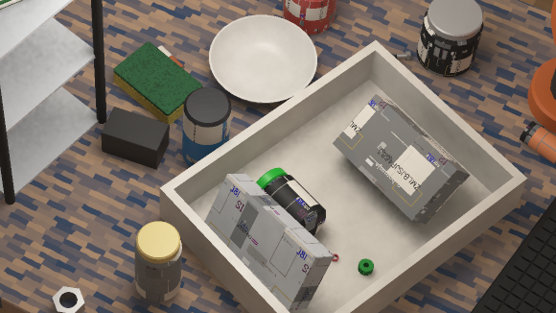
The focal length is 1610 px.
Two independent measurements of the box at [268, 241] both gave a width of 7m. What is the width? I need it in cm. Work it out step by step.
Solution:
7m can't be right, so I'll go by the picture.
Distance: about 212.7 cm
Edges: (245, 264), (291, 215)
Size in the image = sqrt((291 - 245)^2 + (264 - 215)^2) = 67 px
Physical size = distance * size in the image / focal length = 212.7 * 67 / 1610 = 8.9 cm
